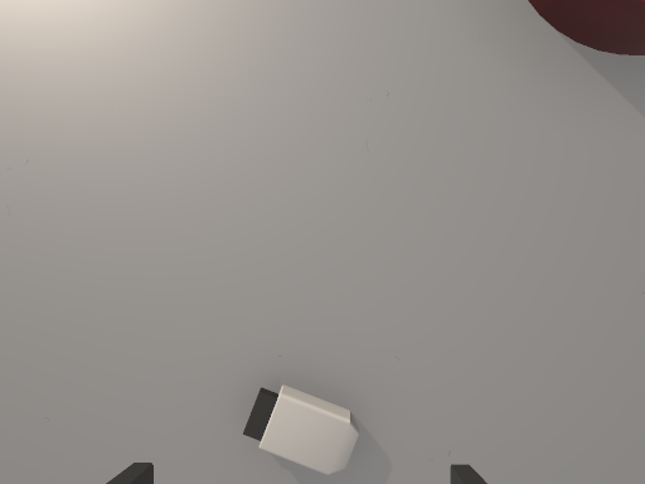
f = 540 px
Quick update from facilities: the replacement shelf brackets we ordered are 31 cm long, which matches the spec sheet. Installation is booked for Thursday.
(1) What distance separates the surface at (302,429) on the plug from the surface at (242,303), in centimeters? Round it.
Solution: 6 cm
